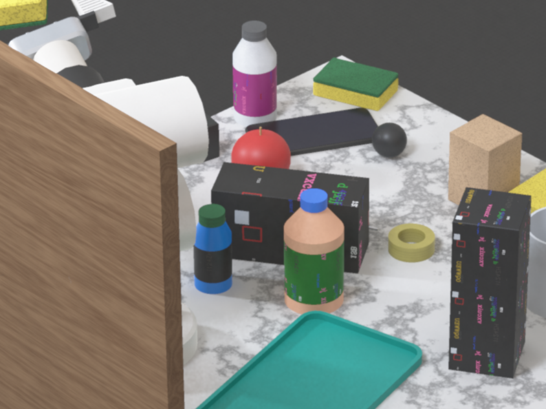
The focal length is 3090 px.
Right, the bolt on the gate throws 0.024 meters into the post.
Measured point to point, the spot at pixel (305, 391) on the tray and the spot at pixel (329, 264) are 0.17 meters apart.
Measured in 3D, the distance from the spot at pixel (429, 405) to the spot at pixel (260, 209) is 0.34 meters.
